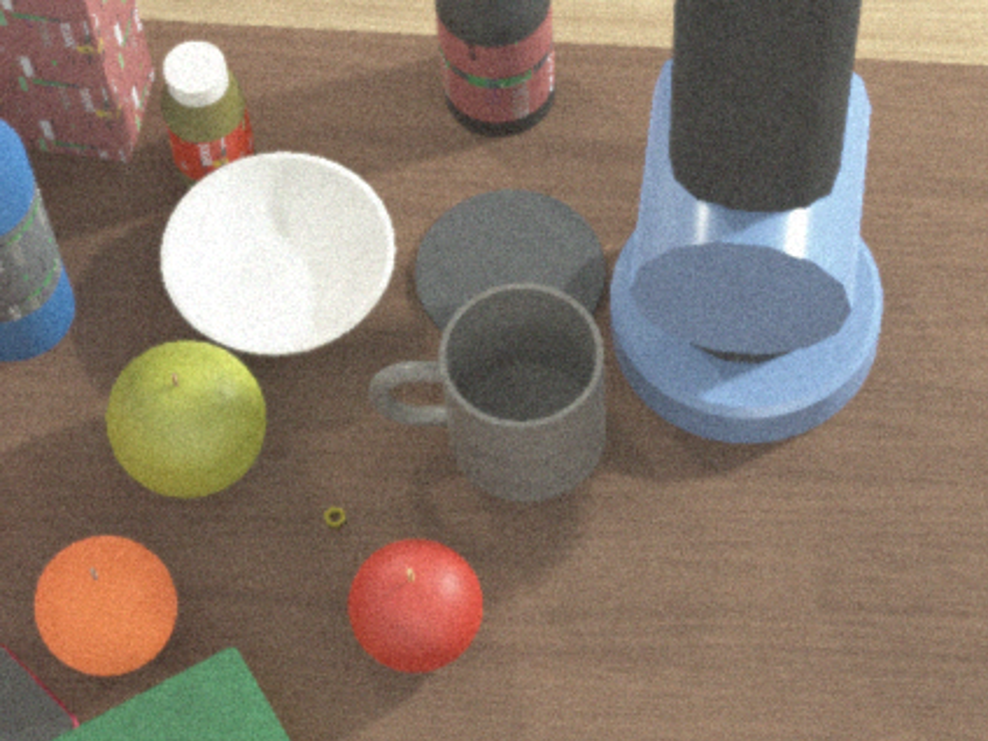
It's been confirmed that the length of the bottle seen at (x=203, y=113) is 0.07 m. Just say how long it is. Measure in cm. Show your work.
True size = 7.0 cm (your figure)
No estimate is needed, so the answer is 7.0 cm.
